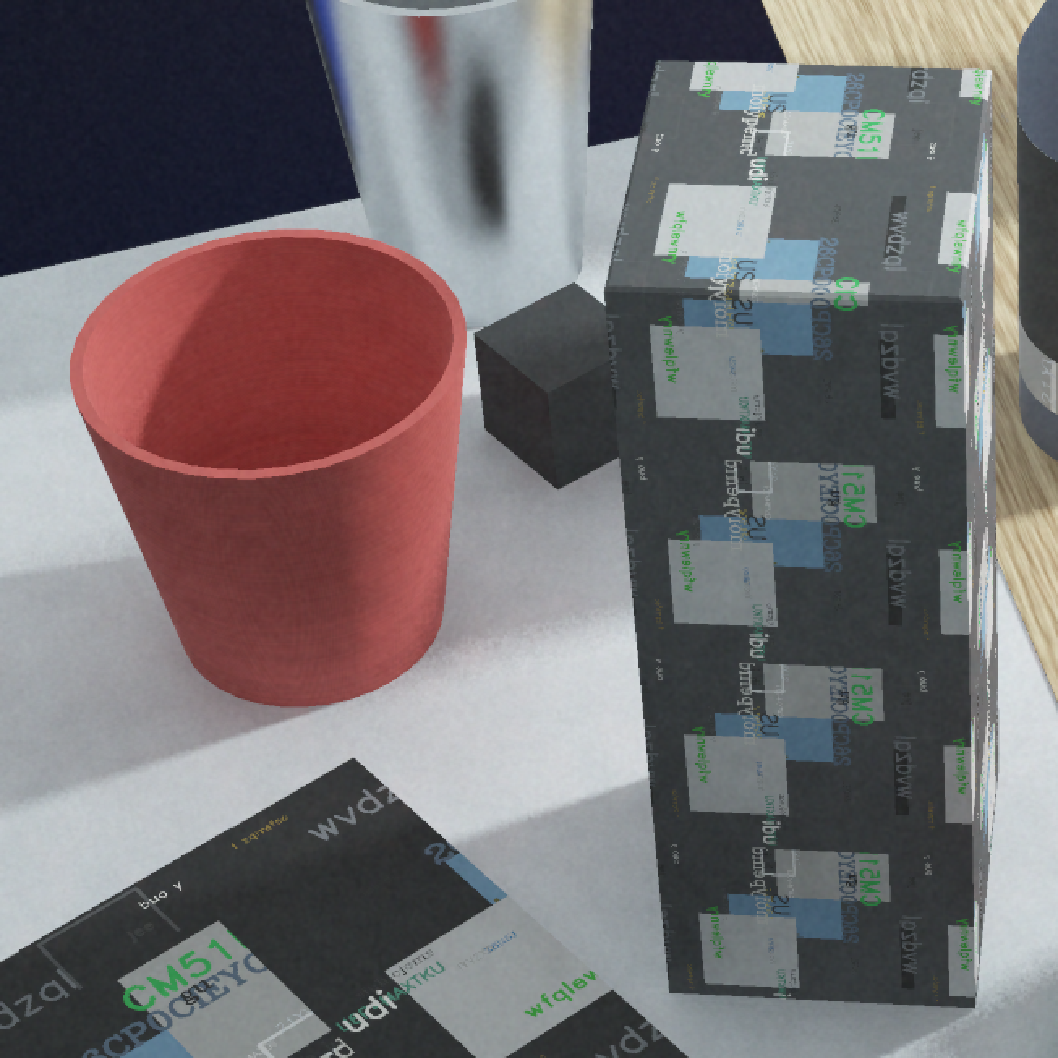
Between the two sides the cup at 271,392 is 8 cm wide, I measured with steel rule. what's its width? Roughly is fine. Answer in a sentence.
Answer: The physical width of the cup at 271,392 comes out to 8 cm.
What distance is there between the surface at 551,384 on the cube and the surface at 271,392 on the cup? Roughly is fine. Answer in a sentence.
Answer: From the surface at 551,384 on the cube to the surface at 271,392 on the cup it is 7 cm.
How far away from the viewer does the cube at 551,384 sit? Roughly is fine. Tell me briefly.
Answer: The cube at 551,384 sits 96 cm from the camera.
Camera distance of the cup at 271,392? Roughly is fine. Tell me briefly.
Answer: The camera depth at the cup at 271,392 is 94 cm.
